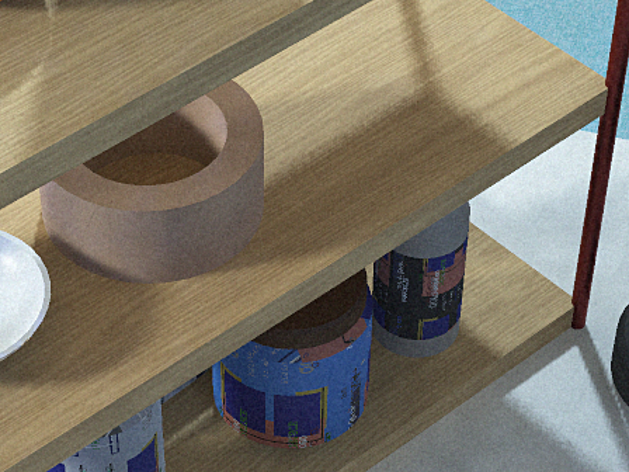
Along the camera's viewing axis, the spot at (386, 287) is 112 centimetres out.
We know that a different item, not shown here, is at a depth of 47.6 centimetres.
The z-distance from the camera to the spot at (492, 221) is 125.5 centimetres.
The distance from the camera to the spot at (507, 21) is 110.1 centimetres.
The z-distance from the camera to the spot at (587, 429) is 113.6 centimetres.
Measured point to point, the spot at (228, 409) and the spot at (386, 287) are 11.3 centimetres apart.
